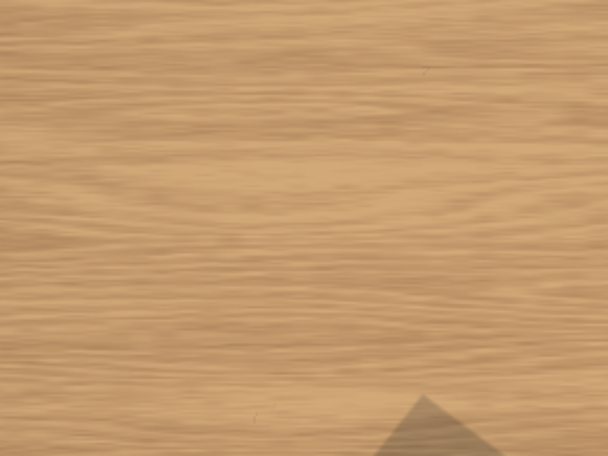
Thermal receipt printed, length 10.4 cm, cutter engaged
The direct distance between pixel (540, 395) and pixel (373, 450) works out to 4.5 cm.
